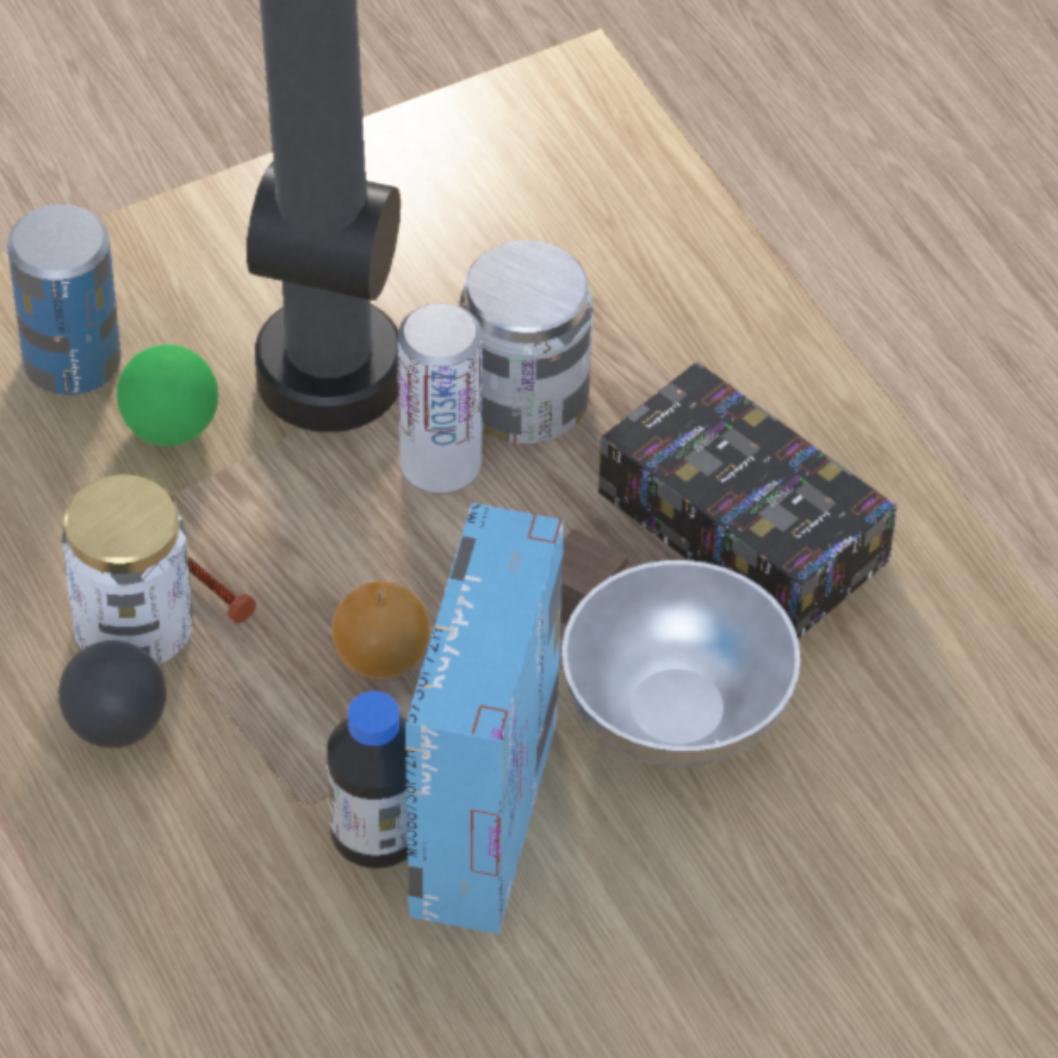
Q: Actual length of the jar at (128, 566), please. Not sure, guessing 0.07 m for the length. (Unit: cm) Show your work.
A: Depth ≈ 244.3 cm
Edge pixels: (118, 476), (132, 642)
Span in pixels = √((132 - 118)² + (642 - 476)²) = 167 px
Focal length ≈ 3960 px
Physical span = depth · span in pixels / focal length = 244.3 · 167 / 3960 = 10.3 cm
